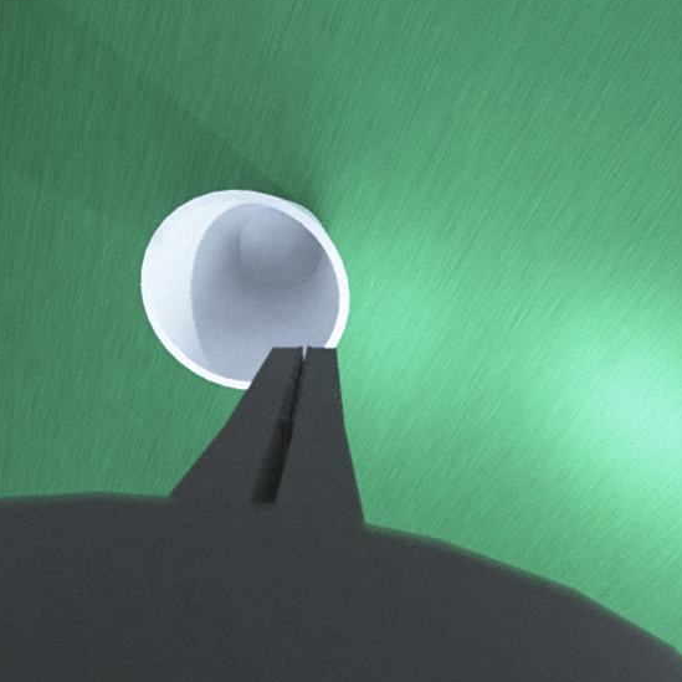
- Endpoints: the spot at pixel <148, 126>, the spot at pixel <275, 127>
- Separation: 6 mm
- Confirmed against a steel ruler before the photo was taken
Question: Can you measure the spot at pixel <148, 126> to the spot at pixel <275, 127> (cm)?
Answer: About 6 centimeters, going by the photo. Is 6 mm a typo?

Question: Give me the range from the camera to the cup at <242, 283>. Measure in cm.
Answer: about 21.5 centimeters

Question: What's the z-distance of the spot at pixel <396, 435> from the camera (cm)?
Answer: about 27.2 centimeters

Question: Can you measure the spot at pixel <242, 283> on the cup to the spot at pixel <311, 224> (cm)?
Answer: about 9.1 centimeters

